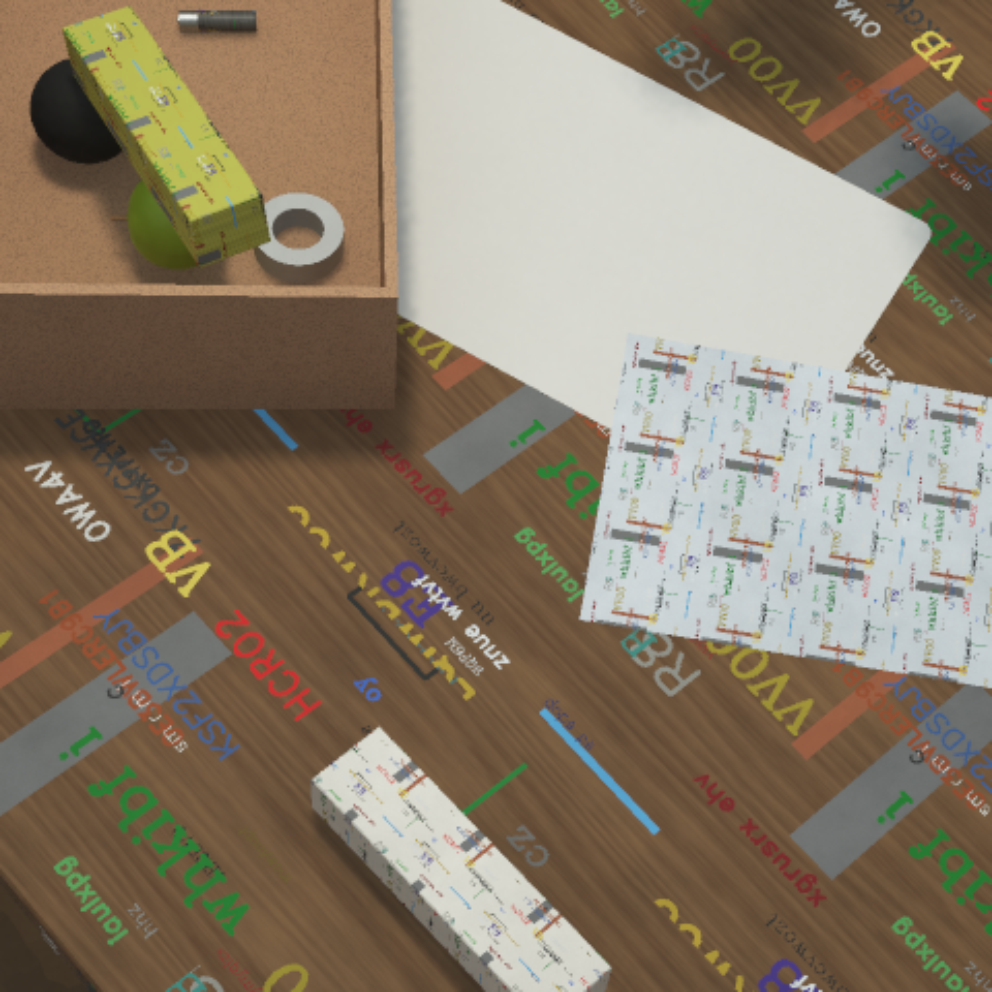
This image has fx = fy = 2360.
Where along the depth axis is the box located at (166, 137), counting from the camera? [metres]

around 1.37 metres

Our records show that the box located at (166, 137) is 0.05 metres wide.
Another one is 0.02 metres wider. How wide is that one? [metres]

0.07 metres

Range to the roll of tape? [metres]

around 1.45 metres

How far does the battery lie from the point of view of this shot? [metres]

around 1.54 metres

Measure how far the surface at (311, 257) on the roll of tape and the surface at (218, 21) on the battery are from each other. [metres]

around 0.2 metres

